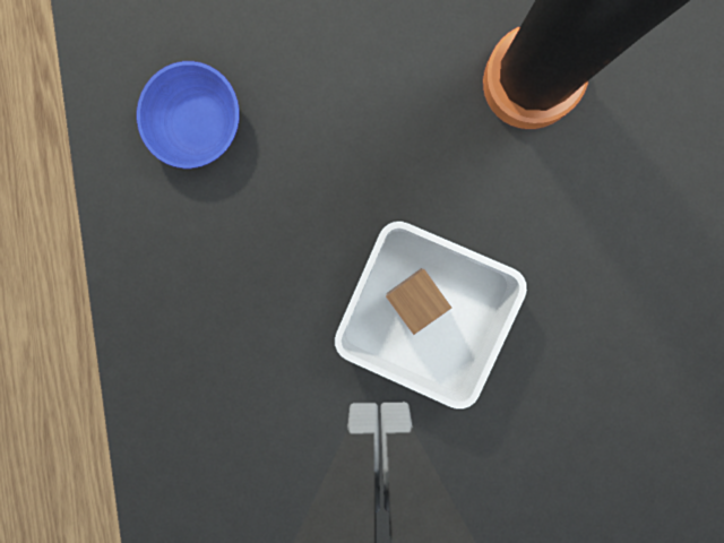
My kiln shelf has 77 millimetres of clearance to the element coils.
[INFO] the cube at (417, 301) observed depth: 358 millimetres
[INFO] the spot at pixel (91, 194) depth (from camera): 423 millimetres
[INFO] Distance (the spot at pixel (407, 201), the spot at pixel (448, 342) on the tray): 142 millimetres
